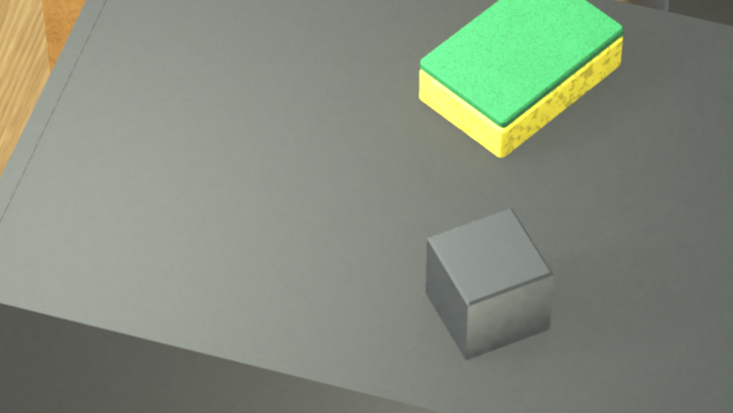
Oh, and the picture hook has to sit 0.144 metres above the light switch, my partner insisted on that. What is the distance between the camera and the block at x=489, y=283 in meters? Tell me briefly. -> Maybe 1.53 m.
